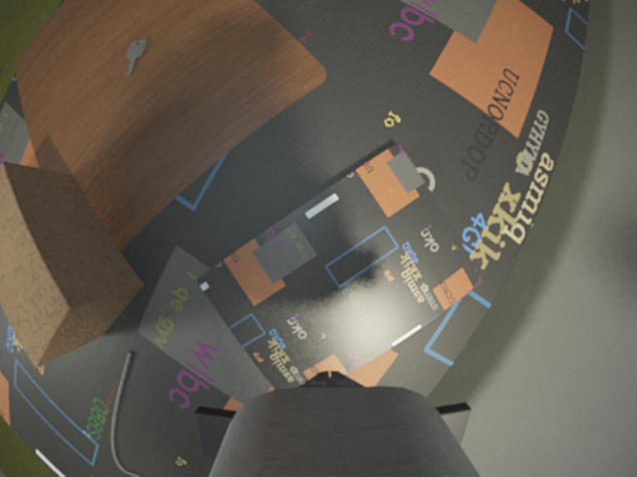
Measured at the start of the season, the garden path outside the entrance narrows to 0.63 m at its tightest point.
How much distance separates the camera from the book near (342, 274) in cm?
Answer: 21.5
